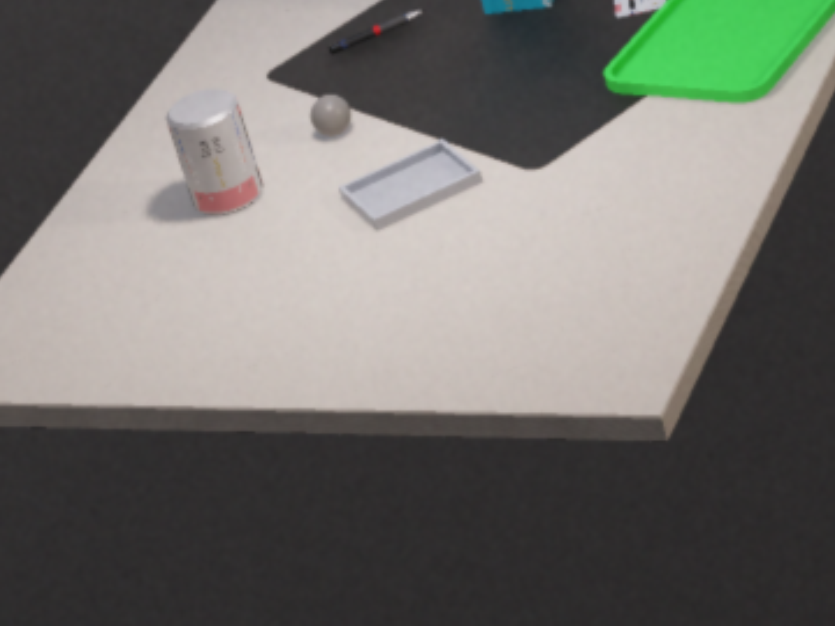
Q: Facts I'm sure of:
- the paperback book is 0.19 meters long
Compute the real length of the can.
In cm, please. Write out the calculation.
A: Distance from the camera ≈ 338.1 cm
Edge pixels: (197, 94), (233, 211)
Size in pixels = √((233 - 197)² + (211 - 94)²) = 122 px
Focal length ≈ 3360 px
Physical size = distance from the camera × size in pixels / focal length = 338.1 × 122 / 3360 = 12.3 cm
